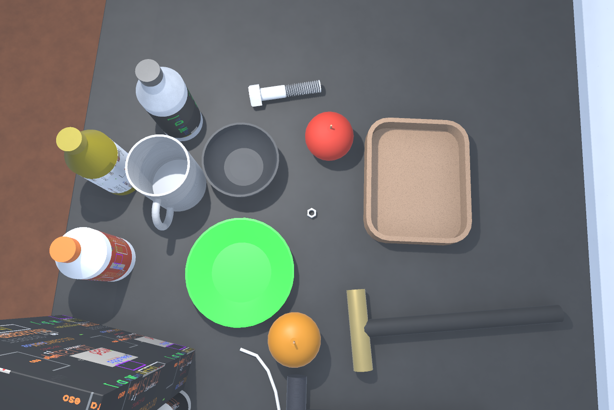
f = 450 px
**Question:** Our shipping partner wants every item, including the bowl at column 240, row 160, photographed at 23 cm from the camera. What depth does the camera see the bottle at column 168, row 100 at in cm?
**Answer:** 57.7 centimetres

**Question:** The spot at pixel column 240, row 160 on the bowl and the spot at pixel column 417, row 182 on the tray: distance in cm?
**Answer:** 27.3 centimetres

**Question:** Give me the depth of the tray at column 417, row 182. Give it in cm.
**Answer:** 68.6 centimetres

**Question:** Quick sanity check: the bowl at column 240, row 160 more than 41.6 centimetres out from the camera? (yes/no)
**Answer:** Yes

